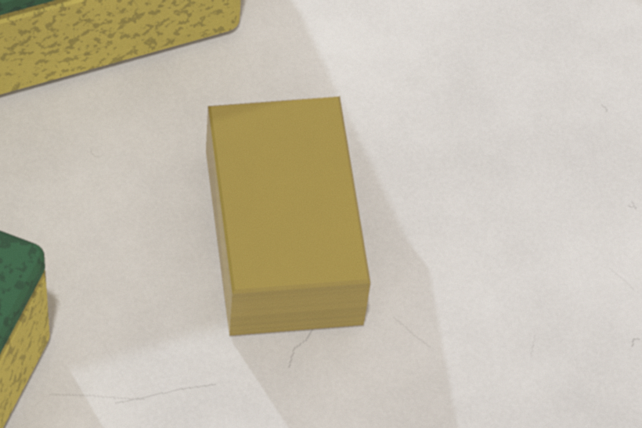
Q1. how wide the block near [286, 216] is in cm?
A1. 3 cm.

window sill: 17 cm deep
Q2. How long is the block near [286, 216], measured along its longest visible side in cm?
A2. 5.1 cm.

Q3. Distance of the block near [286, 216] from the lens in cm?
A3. 50.6 cm.

